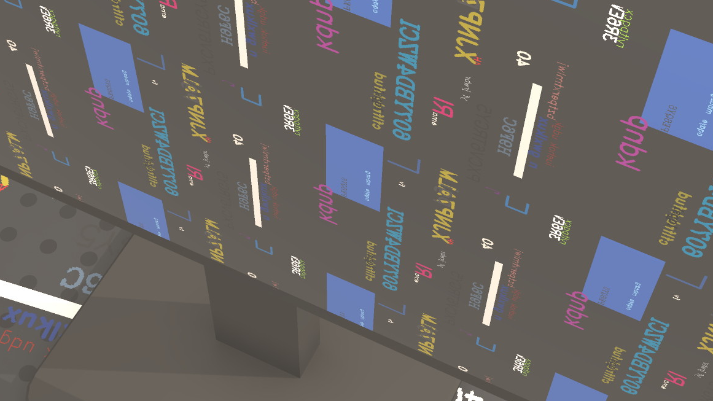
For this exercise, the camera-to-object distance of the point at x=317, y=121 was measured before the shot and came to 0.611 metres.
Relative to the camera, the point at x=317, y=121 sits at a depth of 0.611 metres.
